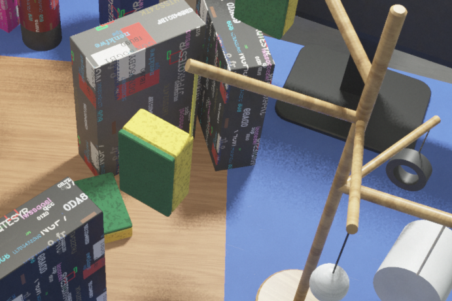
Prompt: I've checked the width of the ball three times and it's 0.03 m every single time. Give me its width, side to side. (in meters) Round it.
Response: 0.03 m

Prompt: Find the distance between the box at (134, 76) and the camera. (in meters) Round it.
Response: 1 m

